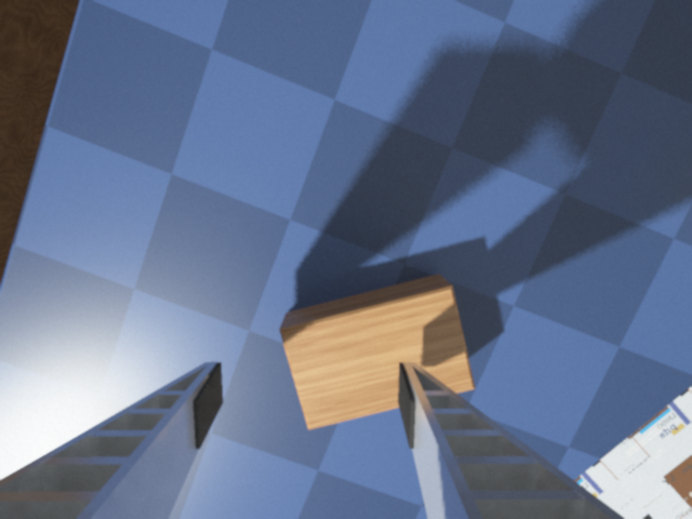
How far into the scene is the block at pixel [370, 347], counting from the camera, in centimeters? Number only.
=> 17.6
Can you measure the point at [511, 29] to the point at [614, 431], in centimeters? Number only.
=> 18.1
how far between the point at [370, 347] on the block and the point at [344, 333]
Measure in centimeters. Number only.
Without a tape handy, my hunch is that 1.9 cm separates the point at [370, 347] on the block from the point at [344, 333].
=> 1.1
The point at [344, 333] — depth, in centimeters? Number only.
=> 17.5
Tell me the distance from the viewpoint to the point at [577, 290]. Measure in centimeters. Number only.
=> 19.9
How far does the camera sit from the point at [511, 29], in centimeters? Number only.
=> 18.2
